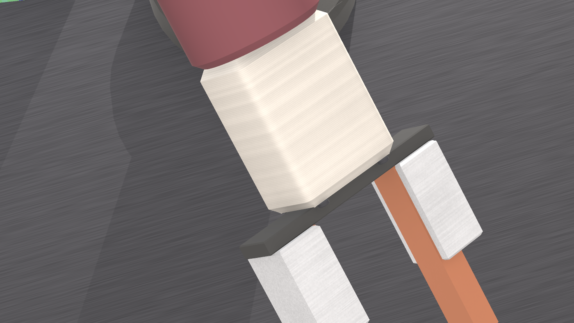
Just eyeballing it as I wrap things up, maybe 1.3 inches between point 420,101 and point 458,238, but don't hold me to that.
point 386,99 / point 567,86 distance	4.4 inches
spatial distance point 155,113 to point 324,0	4.9 inches
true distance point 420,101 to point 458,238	18 inches
